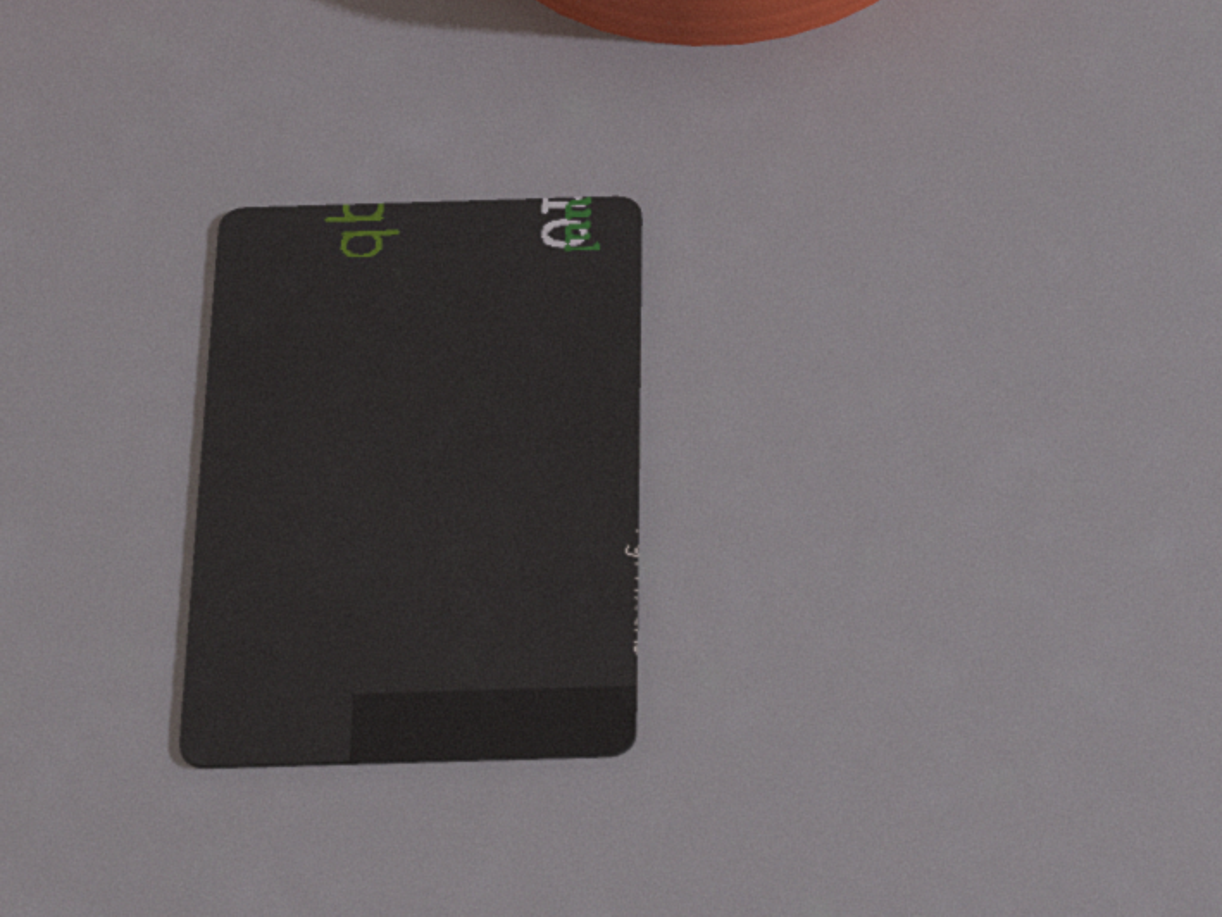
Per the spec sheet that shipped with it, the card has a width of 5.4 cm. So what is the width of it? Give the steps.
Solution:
Actual size: about 5.4 cm (your figure)
So the width is 5.4 cm.
